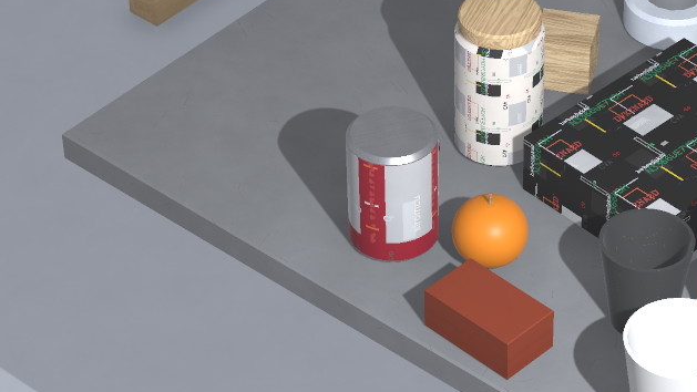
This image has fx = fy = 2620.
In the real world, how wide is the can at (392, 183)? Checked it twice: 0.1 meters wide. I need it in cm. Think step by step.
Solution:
Physical size ~ 10.0 cm, as given
No estimate is needed, so the answer is 10.0 cm.
